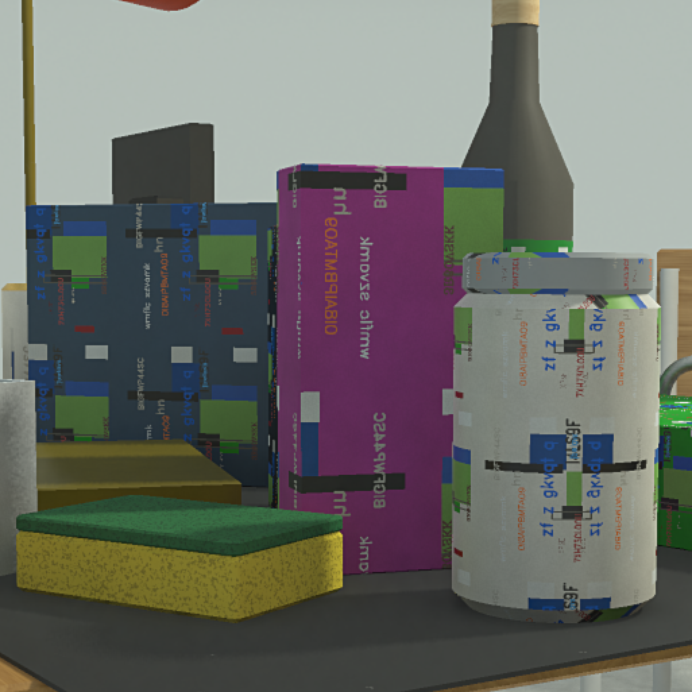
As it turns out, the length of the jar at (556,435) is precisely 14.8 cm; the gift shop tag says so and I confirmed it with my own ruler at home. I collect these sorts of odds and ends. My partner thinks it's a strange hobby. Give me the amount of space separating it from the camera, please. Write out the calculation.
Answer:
Real size ~ 14.8 cm (as stated)
Edges: (554, 622), (557, 253)
Size in the image = sqrt((557 - 554)**2 + (622 - 253)**2) = 369 px
Focal length ~ 1530 px
Distance = focal length * real size / size in the image = 1530 * 14.8 / 369 = 61.4 cm
